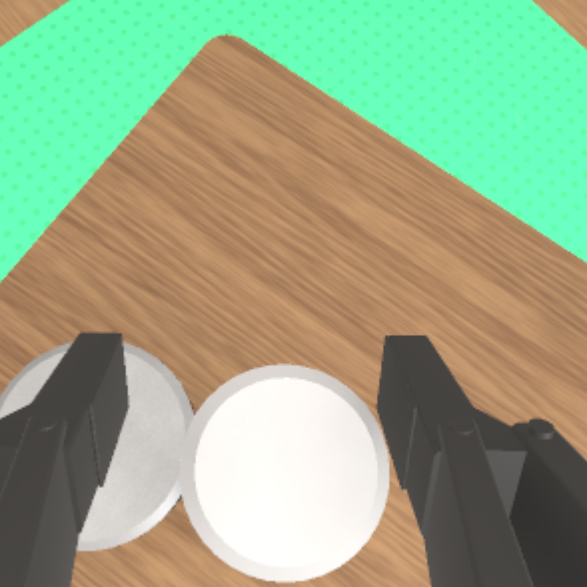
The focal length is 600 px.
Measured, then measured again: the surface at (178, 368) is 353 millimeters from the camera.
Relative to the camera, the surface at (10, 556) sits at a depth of 101 millimeters.
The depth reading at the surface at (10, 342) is 346 millimeters.
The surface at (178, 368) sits 353 millimeters from the camera.
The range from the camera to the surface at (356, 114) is 411 millimeters.
